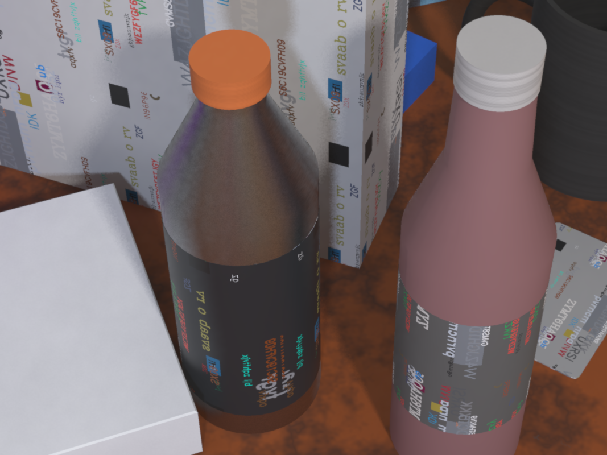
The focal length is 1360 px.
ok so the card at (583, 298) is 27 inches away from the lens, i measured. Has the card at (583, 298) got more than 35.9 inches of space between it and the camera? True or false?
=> false
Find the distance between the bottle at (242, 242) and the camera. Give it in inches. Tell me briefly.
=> The depth is 21.1 inches.
